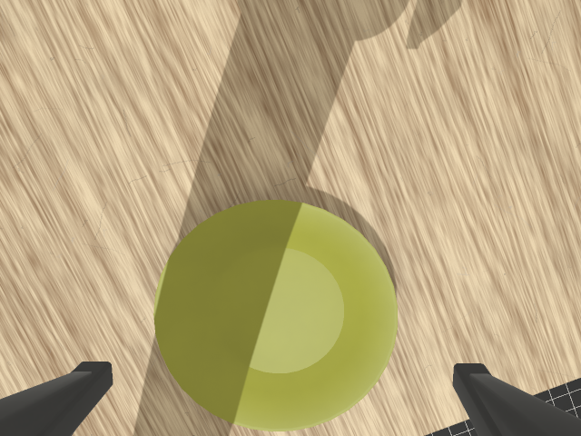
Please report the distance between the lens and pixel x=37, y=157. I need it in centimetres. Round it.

Around 39 centimetres.

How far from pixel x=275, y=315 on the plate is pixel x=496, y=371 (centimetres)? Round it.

Just about 20 centimetres.

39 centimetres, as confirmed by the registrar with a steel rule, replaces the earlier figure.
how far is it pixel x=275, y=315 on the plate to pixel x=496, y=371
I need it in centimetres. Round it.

Straight line: 39 centimetres.

